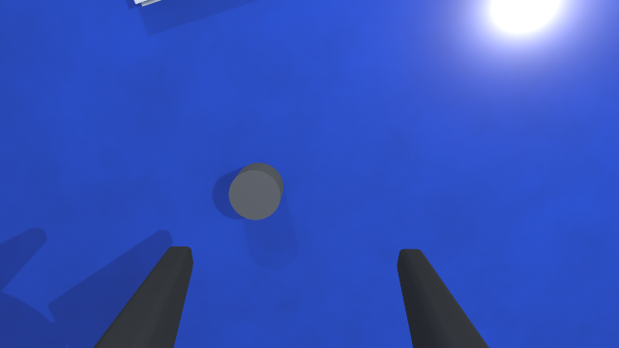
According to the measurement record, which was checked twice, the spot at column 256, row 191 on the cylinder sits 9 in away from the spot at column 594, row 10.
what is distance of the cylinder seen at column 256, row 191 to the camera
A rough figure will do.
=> 10 in
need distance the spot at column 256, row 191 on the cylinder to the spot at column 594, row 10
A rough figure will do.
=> 9 in
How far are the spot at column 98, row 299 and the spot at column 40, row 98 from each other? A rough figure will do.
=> 6 in
